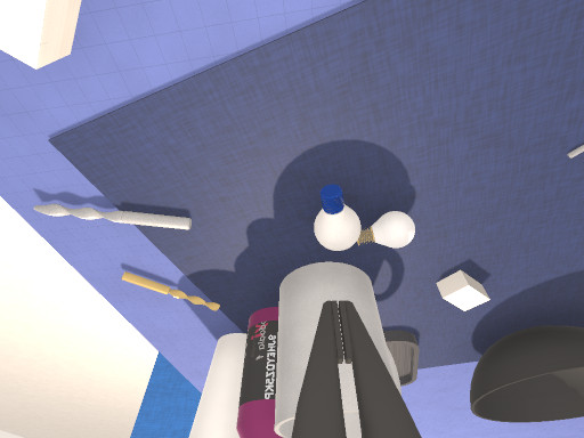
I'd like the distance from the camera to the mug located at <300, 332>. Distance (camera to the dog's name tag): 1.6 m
0.213 m.
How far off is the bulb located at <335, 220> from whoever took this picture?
0.185 m.
